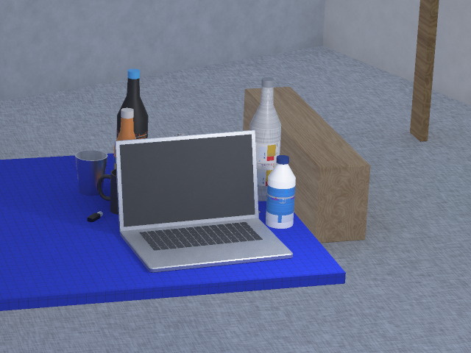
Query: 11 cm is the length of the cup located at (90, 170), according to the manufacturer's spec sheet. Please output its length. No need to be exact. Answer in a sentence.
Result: The longest visible dimension of the cup located at (90, 170) is 11 cm.
